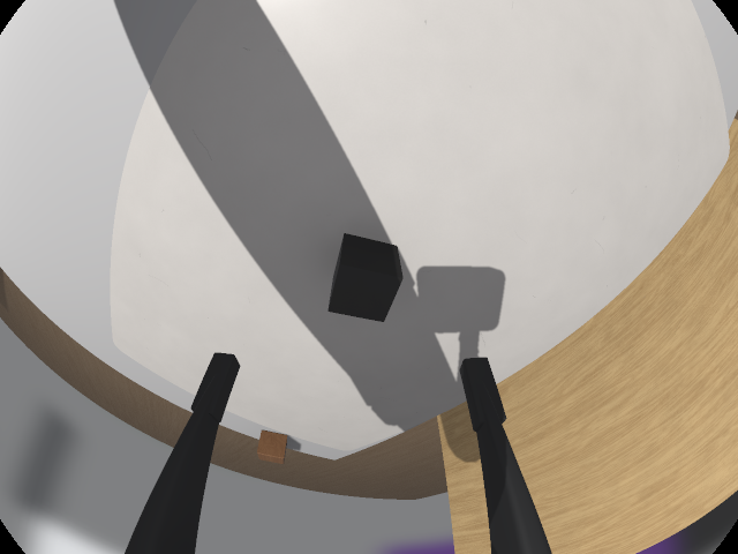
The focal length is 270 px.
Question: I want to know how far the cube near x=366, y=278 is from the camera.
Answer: The distance between the lens and the cube near x=366, y=278 is 13.1 centimeters.

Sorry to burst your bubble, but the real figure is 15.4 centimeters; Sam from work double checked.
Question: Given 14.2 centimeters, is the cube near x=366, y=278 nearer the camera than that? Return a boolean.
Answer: false

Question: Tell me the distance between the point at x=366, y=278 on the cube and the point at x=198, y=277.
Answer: Going straight from the point at x=366, y=278 on the cube to the point at x=198, y=277 covers 14.6 centimeters.

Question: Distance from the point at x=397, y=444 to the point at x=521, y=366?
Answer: The 3D distance between the point at x=521, y=366 and the point at x=397, y=444 comes to 248 centimeters.

